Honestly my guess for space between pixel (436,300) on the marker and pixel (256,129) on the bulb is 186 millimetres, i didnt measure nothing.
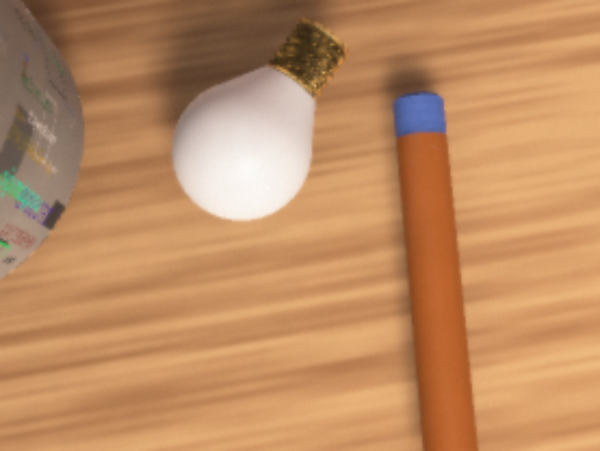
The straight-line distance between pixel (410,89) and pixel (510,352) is 64 millimetres.
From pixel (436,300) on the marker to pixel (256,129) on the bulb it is 53 millimetres.
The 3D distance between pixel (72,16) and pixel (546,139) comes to 116 millimetres.
